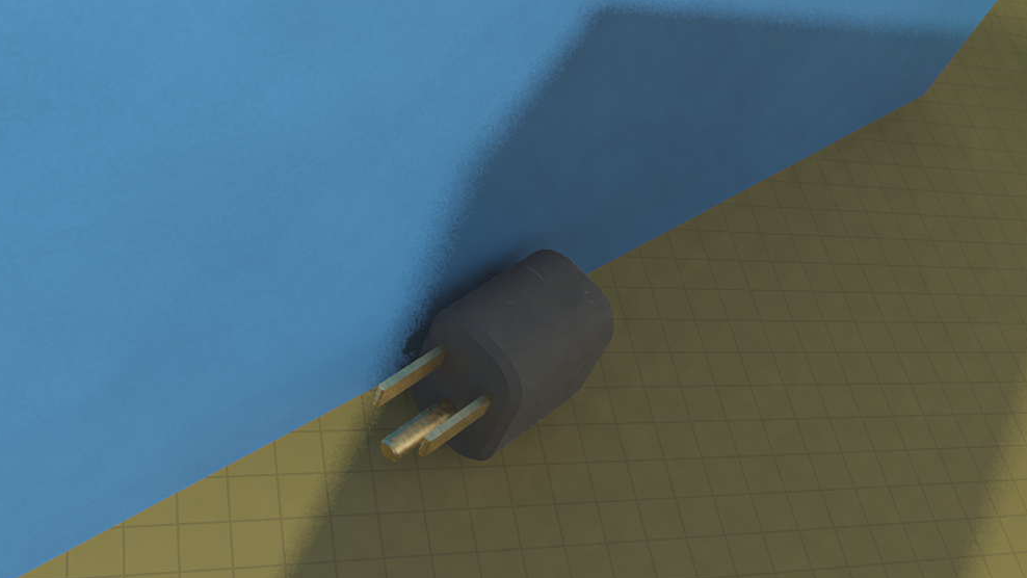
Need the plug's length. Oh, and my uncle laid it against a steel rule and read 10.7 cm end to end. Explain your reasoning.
Physical span = 10.7 cm (your figure)
So the length is 10.7 cm.
